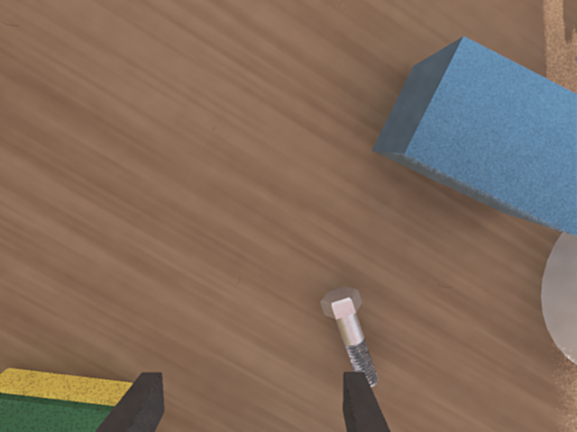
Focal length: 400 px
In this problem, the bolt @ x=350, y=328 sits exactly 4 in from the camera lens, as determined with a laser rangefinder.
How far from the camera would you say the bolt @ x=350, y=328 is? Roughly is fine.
4 in, going by the figure you gave.
